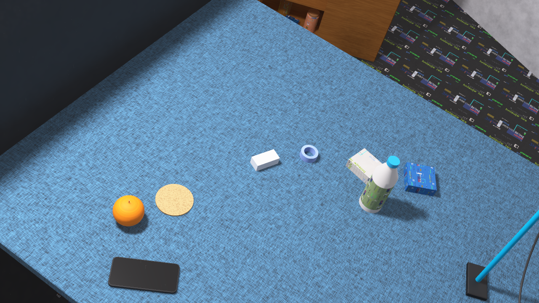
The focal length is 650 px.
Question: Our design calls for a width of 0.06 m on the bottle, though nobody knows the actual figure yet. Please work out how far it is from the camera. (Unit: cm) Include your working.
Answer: Real size ≈ 6.0 cm
Edge pixels: (370, 177), (391, 190)
Size in the image = √((391 − 370)² + (190 − 177)²) = 25 px
Distance = focal length × real size / size in the image = 650 × 6.0 / 25 = 156.0 cm
